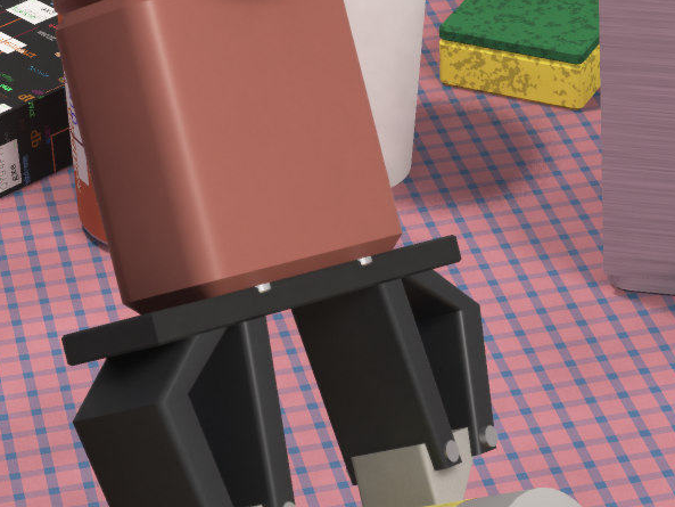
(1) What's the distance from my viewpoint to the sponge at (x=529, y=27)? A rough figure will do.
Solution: approx. 1.07 meters
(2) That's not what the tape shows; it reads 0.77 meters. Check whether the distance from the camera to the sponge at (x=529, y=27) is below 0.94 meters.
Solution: yes
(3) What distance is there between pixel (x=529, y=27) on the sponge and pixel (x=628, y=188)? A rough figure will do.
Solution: approx. 0.13 meters
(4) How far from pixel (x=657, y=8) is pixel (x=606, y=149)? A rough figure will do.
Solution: approx. 0.05 meters
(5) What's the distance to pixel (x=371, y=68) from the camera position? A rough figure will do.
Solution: approx. 0.7 meters
